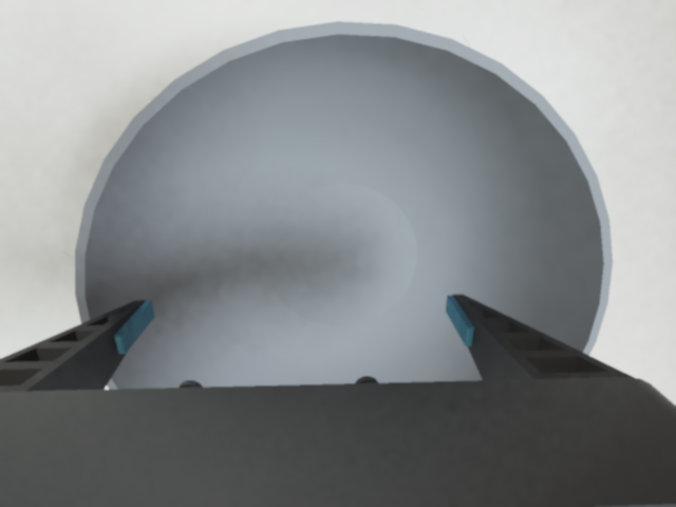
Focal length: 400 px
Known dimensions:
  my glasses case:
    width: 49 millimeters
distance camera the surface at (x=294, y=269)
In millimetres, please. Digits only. 190
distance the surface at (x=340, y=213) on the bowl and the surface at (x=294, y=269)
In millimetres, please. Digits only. 35
